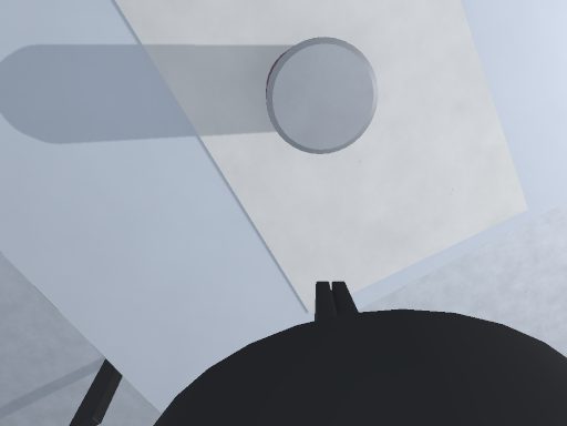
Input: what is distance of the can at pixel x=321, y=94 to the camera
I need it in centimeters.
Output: About 25.1 centimeters.
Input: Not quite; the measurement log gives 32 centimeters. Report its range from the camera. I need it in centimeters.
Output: 32 centimeters.
